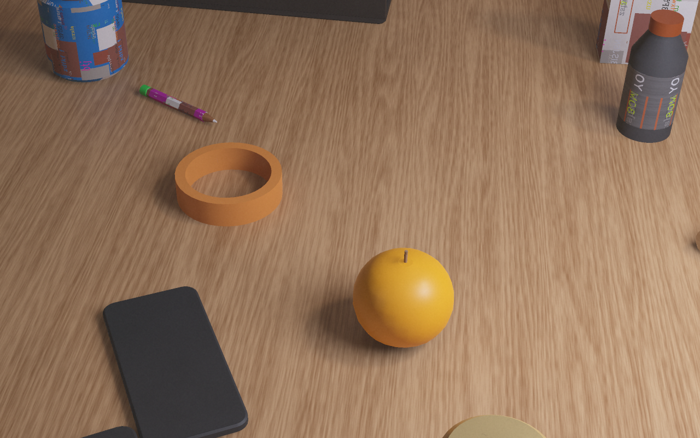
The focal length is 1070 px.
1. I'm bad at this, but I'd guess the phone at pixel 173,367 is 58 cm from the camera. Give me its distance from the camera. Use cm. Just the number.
78.2
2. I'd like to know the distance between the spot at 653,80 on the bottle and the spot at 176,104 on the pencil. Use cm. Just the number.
46.1
